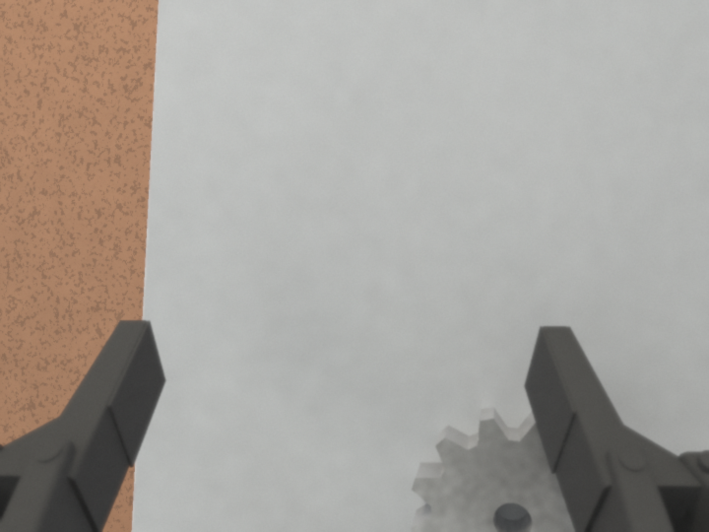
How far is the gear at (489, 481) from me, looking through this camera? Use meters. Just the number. 0.157
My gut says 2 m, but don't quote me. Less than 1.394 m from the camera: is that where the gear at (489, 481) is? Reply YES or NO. YES
